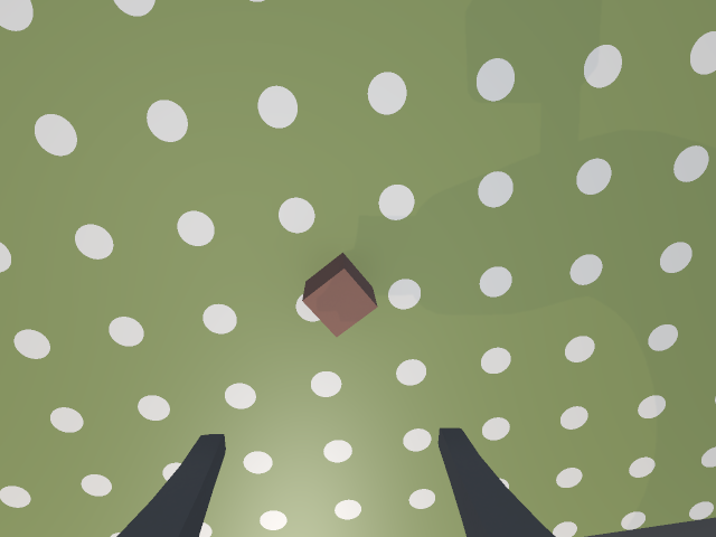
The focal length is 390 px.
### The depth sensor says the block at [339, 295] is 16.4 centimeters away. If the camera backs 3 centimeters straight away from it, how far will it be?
That would be 19.4 centimeters.

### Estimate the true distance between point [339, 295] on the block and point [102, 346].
Straight line: 12.1 centimeters.

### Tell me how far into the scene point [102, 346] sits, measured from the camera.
19 centimeters.

